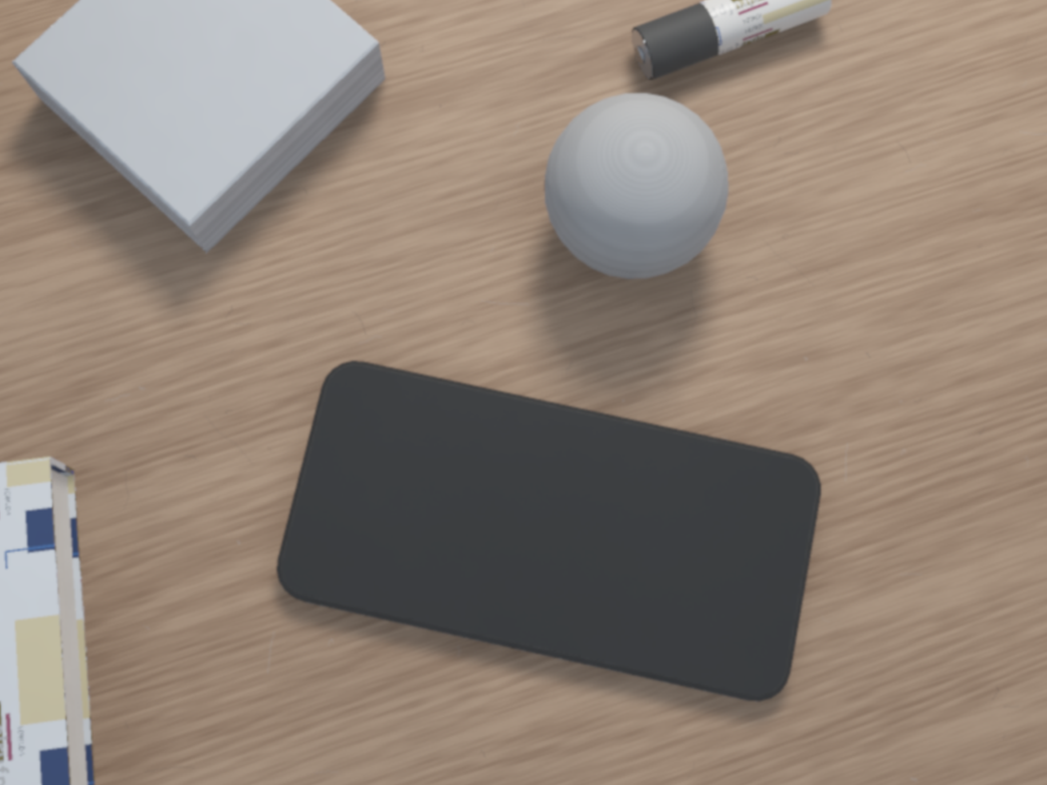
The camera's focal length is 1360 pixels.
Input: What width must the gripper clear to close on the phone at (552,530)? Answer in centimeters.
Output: 7.6 cm
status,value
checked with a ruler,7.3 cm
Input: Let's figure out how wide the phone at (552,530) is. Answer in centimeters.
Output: 7.3 cm
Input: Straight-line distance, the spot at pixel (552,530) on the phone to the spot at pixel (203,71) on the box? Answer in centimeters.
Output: 17.4 cm
